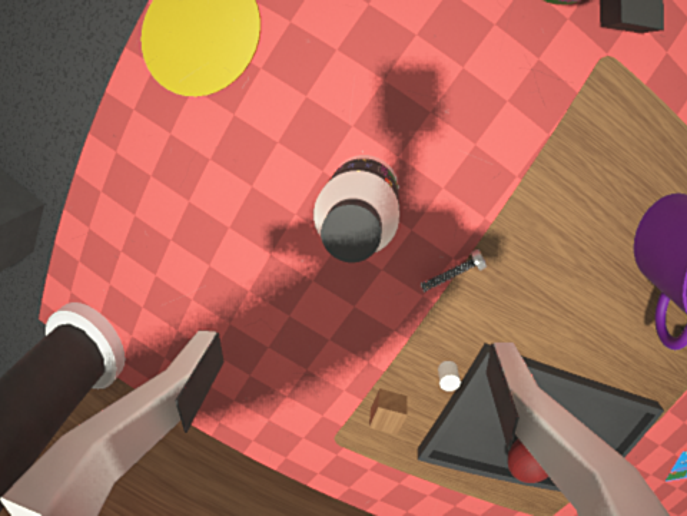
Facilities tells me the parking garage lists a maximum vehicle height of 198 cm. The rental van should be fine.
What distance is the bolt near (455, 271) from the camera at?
Around 31 cm.
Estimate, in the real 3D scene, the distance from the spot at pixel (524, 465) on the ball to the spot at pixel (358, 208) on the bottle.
Around 29 cm.
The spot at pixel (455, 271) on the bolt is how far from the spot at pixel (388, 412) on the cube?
Around 13 cm.
